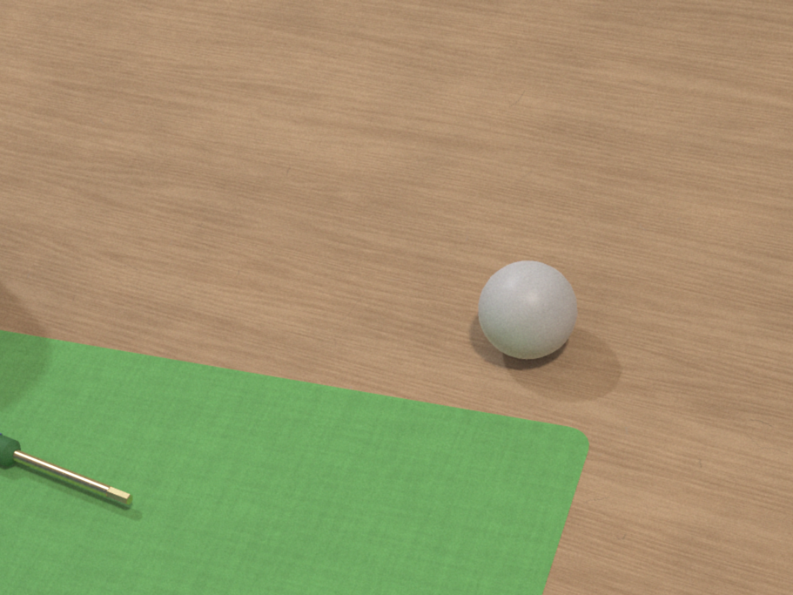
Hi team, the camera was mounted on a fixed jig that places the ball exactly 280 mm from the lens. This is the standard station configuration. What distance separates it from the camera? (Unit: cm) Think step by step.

Distance = 28.0 cm (as stated)
So the depth is 28.0 cm.
